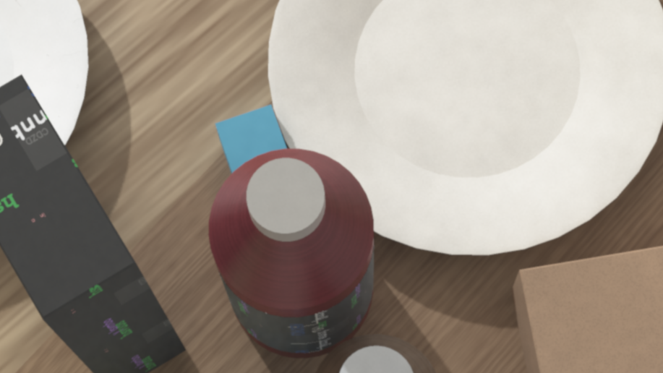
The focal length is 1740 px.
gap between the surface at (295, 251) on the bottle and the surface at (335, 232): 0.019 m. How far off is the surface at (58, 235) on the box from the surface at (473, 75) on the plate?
0.281 m
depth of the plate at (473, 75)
0.864 m
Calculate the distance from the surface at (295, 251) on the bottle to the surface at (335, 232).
0.019 m
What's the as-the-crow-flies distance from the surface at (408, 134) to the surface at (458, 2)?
0.074 m
